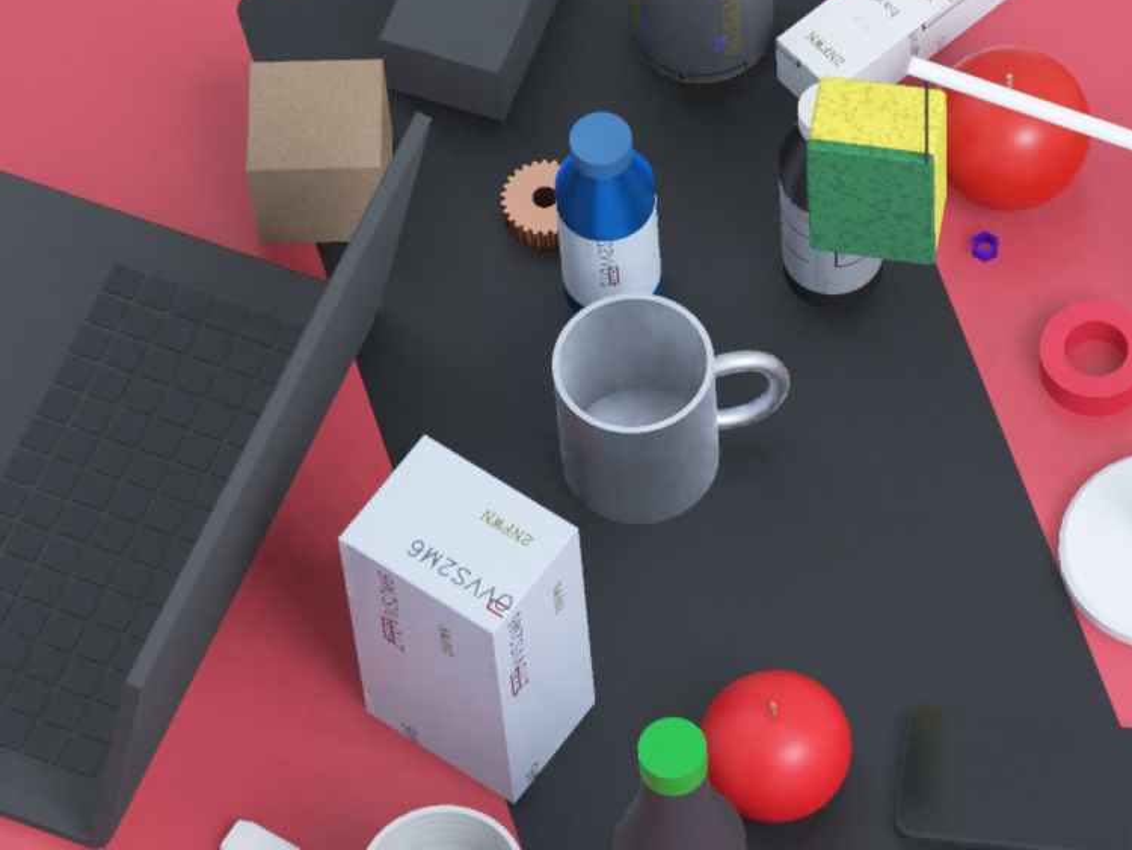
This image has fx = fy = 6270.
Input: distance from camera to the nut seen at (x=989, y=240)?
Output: approx. 3.15 m
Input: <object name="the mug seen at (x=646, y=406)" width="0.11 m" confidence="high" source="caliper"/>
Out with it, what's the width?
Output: 0.11 m
